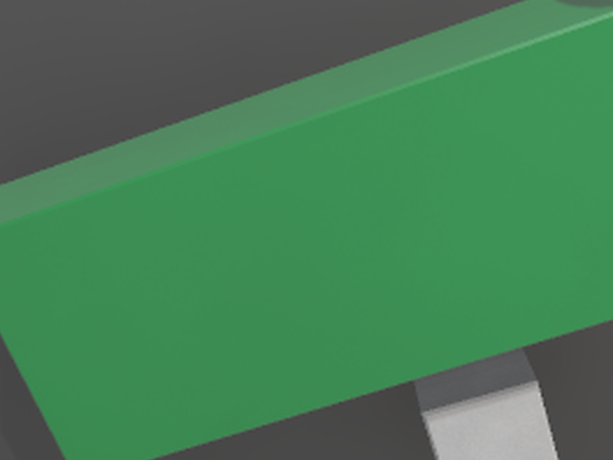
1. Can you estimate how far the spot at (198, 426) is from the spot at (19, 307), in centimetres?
~5.2 centimeters
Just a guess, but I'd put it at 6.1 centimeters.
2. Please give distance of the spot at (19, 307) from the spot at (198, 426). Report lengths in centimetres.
~5.2 centimeters
